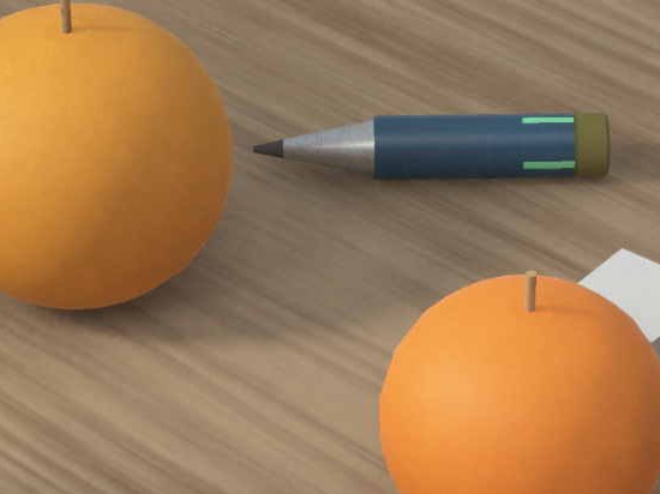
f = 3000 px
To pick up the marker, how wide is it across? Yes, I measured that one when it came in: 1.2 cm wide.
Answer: It's 1.2 cm.
